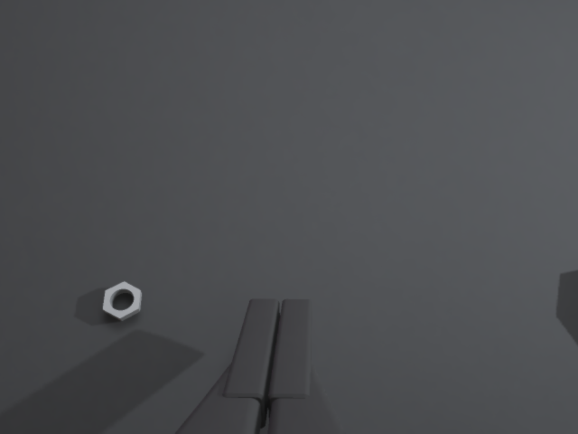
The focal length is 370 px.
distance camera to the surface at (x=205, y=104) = 0.158 metres
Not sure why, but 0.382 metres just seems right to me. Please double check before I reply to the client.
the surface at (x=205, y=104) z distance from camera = 0.158 metres
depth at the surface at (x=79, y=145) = 0.136 metres
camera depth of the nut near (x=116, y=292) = 0.116 metres
